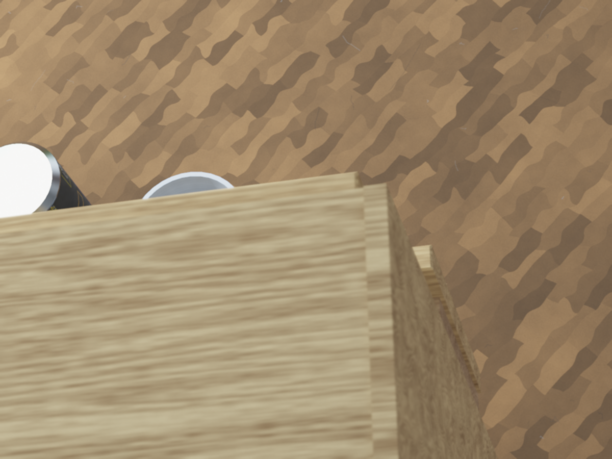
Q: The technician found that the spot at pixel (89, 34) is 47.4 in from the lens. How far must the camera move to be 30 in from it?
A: 17.4 in
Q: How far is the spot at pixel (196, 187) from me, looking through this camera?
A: ~40.7 in
